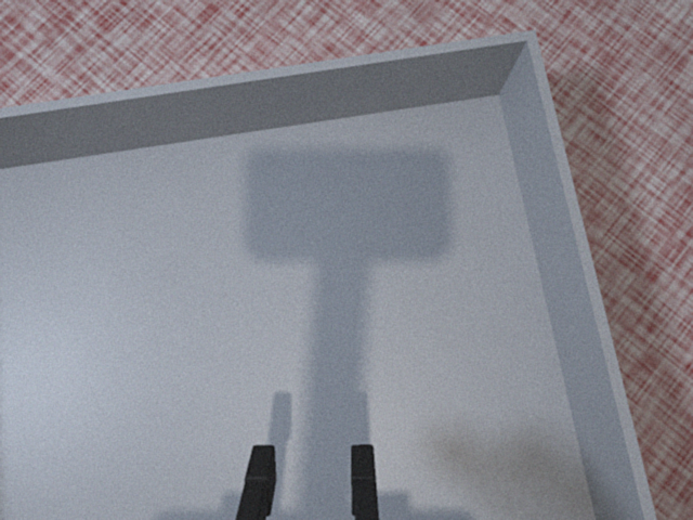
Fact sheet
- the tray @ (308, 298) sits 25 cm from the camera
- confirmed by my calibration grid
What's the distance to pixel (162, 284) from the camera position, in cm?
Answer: 25.2 cm
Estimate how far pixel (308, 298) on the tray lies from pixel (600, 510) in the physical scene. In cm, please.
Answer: 14.6 cm
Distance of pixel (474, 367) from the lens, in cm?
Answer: 24.3 cm
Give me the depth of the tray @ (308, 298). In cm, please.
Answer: 25 cm
